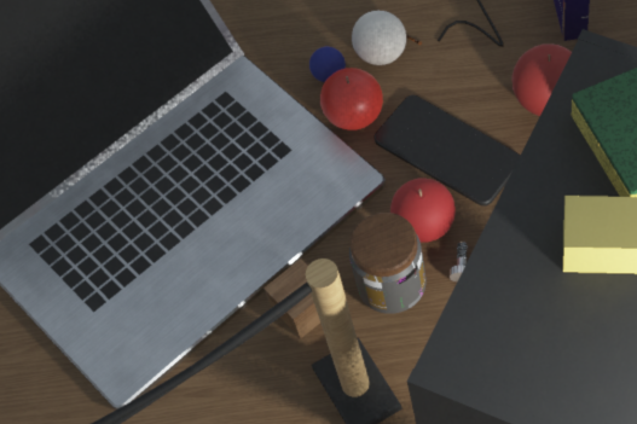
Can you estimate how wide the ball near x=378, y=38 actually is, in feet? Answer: roughly 0.2 ft
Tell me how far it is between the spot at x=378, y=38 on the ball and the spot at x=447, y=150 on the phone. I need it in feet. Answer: roughly 0.5 ft
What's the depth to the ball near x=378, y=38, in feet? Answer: roughly 4.8 ft
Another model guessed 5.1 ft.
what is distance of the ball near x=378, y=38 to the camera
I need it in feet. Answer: roughly 4.8 ft
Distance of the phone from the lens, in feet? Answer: roughly 4.7 ft
